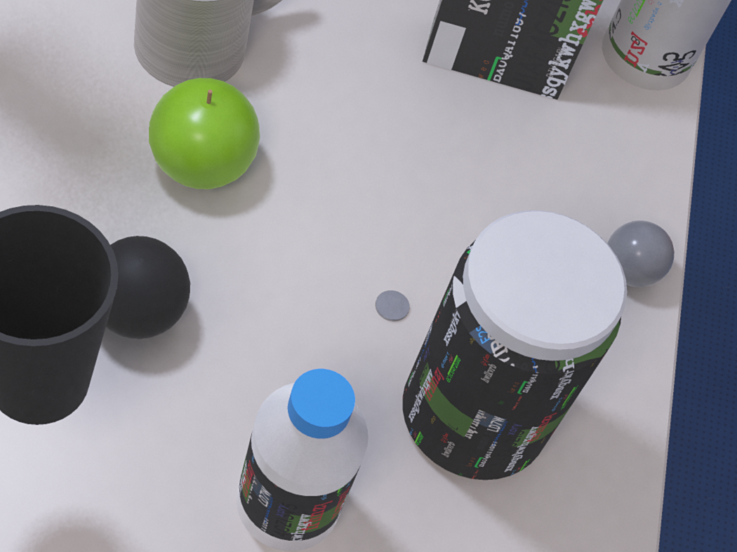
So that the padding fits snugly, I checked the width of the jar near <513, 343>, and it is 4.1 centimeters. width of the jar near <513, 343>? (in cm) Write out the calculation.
Physical span ≈ 4.1 cm (your figure)
Answer: 4.1 cm
